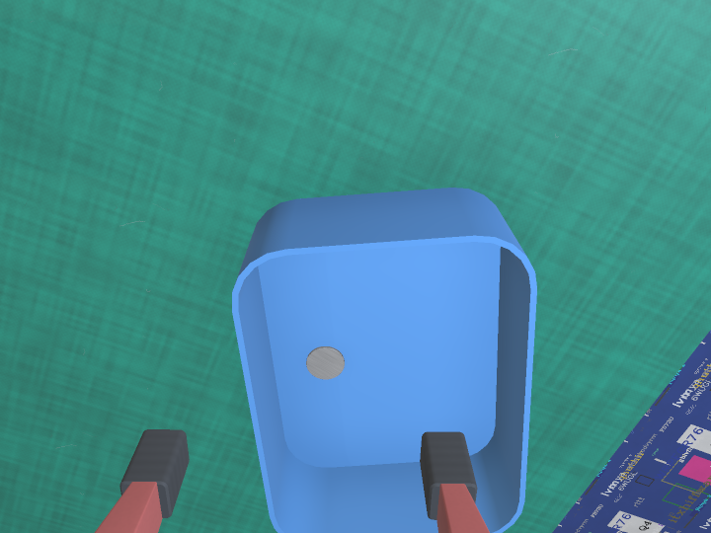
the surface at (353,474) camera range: 16 inches
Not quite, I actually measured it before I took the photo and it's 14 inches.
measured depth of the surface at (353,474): 14 inches
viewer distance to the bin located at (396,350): 13 inches
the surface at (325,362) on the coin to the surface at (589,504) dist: 48 inches
